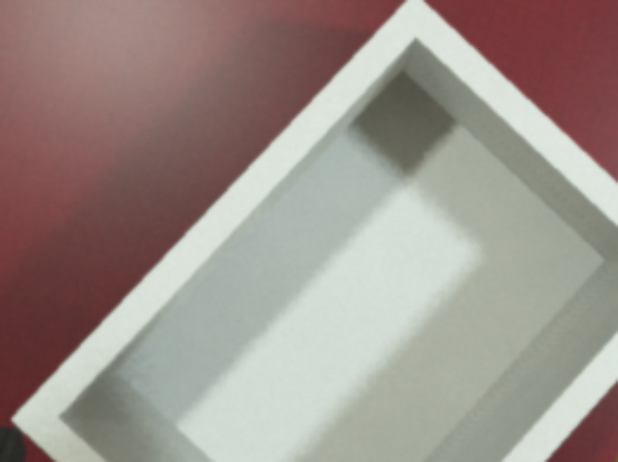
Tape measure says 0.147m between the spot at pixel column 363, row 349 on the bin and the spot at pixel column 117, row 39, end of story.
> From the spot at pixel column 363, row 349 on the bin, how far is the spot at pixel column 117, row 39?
0.147m
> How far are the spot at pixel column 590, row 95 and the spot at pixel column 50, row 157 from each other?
around 0.203m
